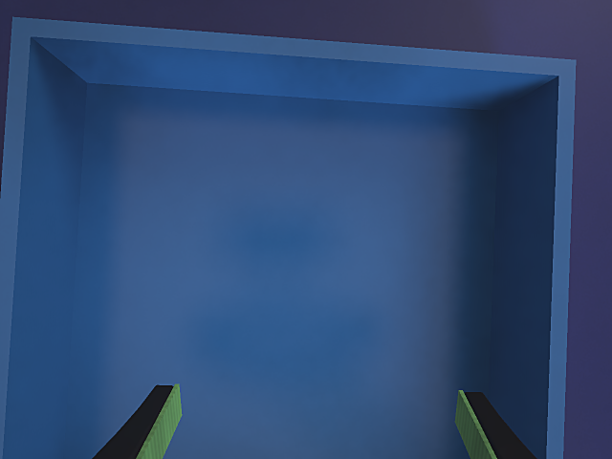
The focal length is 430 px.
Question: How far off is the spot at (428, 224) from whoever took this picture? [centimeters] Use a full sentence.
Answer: The range from the camera to the spot at (428, 224) is 12.9 cm.

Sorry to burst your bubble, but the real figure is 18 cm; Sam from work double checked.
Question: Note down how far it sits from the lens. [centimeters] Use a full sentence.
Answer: The spot at (428, 224) is at a depth of 18 cm.

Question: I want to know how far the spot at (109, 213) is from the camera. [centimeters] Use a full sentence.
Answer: Measured from the camera, the spot at (109, 213) is 17.2 cm away.

